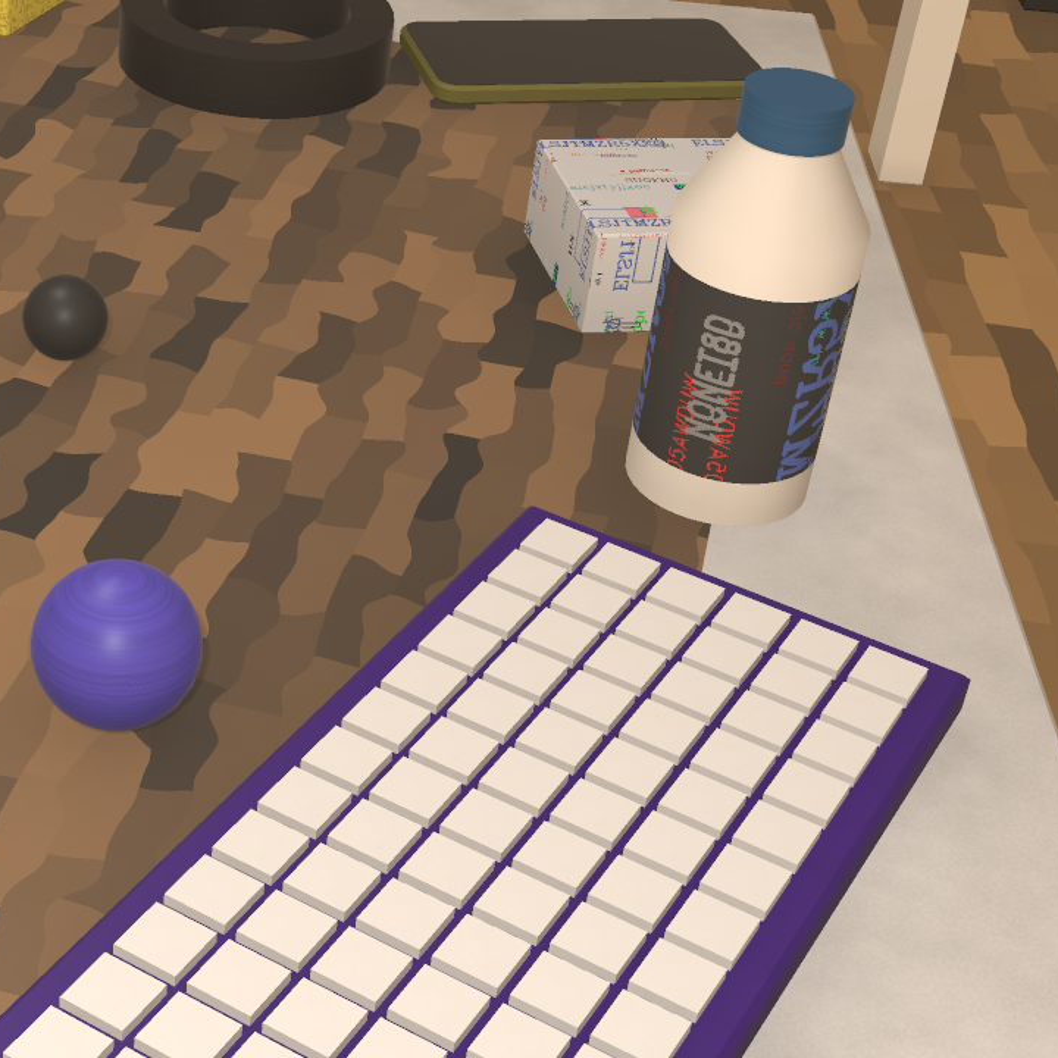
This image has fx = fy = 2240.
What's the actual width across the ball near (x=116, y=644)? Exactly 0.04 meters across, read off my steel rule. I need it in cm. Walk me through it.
Actual size = 4.0 cm, as given
Answer: 4.0 cm
